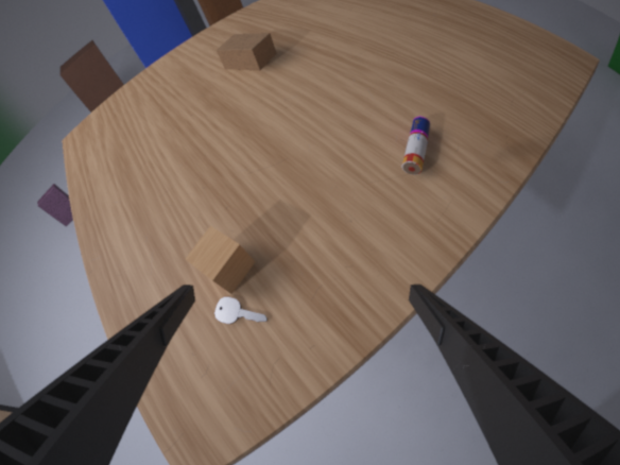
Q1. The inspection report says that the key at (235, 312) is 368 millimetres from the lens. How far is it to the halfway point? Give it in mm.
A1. 184 millimetres

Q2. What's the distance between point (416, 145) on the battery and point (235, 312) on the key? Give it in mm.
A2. 317 millimetres

